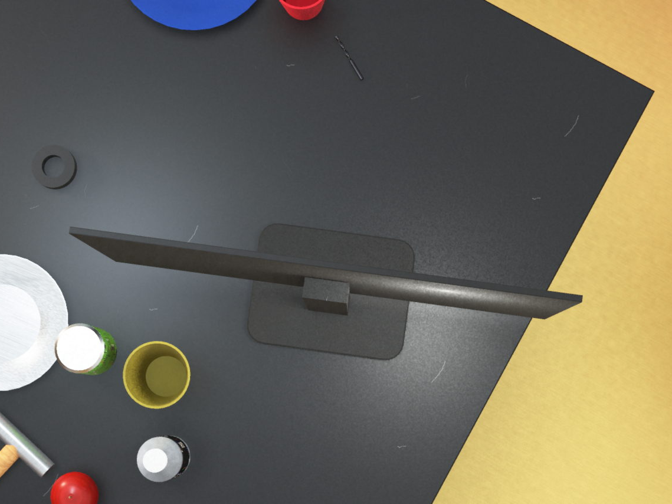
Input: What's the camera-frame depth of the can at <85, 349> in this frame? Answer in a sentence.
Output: In camera coordinates, the can at <85, 349> has a depth of 2.13 metres.
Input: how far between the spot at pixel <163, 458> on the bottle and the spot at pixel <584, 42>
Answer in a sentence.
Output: The Euclidean distance from the spot at pixel <163, 458> on the bottle to the spot at pixel <584, 42> measures 1.41 metres.
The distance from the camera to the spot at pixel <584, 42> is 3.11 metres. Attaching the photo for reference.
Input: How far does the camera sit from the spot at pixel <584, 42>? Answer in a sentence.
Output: The spot at pixel <584, 42> is at a depth of 3.11 metres.
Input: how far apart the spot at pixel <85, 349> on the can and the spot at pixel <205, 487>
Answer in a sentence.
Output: The spot at pixel <85, 349> on the can and the spot at pixel <205, 487> are 0.27 metres apart.
